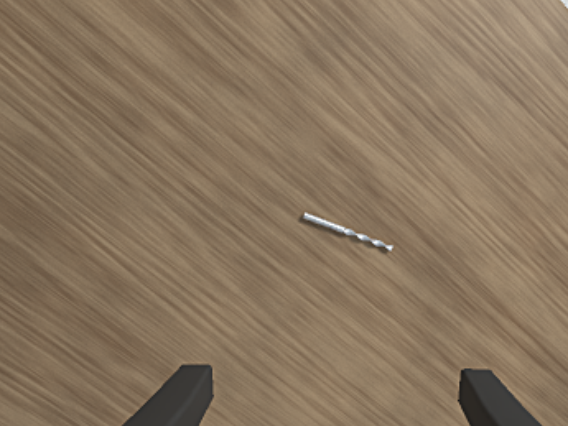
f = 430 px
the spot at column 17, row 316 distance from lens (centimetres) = 22.3
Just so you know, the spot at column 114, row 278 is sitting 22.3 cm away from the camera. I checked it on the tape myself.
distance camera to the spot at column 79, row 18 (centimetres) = 21.8
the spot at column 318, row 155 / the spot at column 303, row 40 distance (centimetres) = 5.5
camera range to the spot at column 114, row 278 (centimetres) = 22.3
